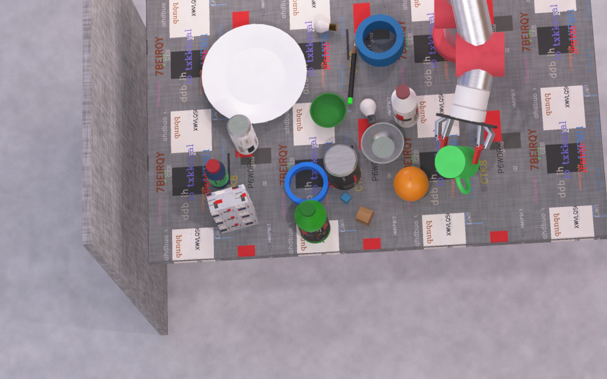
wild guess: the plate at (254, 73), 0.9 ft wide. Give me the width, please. The physical width of the plate at (254, 73) comes out to 0.8 ft.
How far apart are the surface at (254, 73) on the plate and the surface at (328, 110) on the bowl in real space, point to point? Taking depth into account, the surface at (254, 73) on the plate and the surface at (328, 110) on the bowl are 0.6 ft apart.
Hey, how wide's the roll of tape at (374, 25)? The width across the roll of tape at (374, 25) works out to 0.3 ft.
